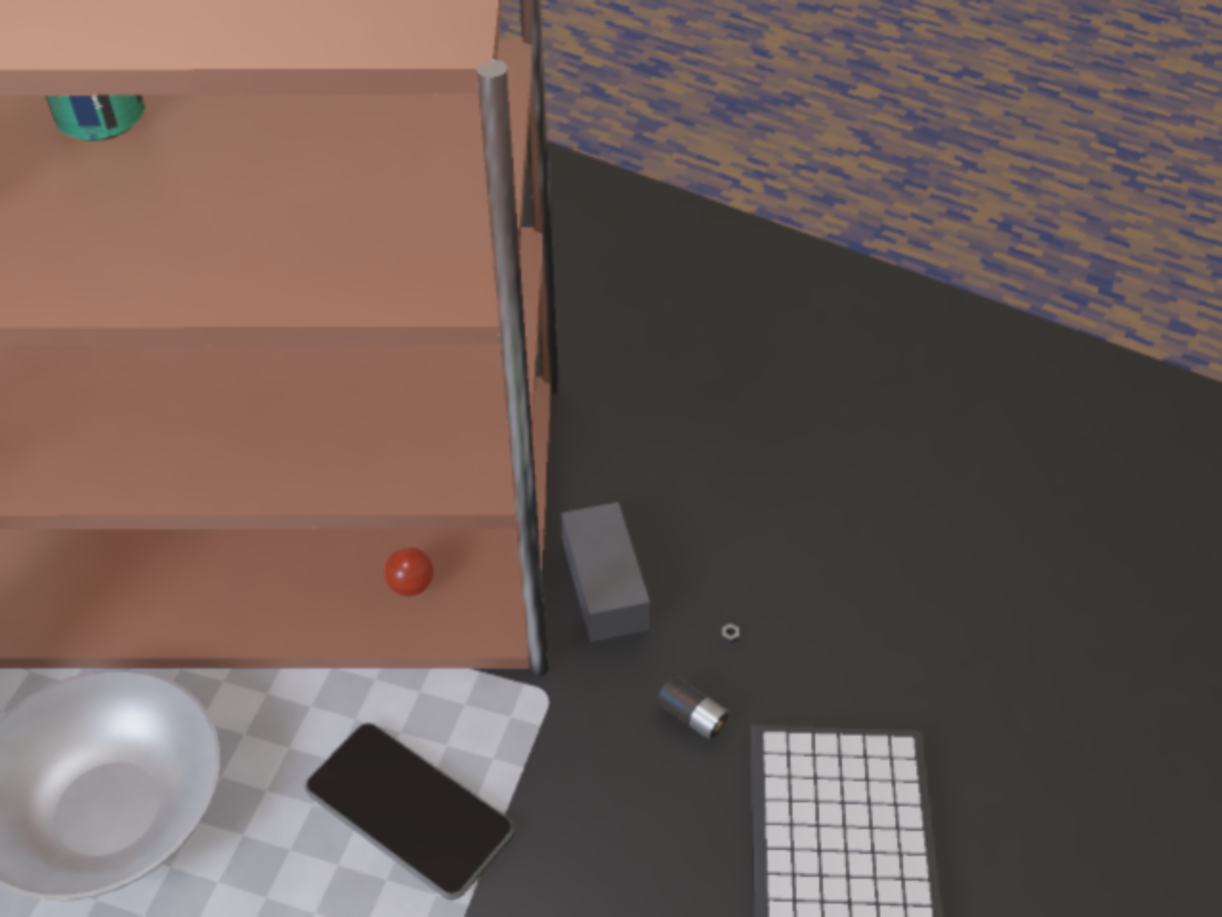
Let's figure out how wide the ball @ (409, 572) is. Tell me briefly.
Maybe 3.8 cm.

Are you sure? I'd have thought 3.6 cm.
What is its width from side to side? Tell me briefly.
3.8 cm

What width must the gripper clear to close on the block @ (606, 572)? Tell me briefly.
That'd be about 5.3 cm.

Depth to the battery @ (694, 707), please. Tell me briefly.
Roughly 108.1 cm from the viewpoint.

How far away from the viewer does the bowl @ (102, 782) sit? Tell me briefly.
106.4 cm, roughly.

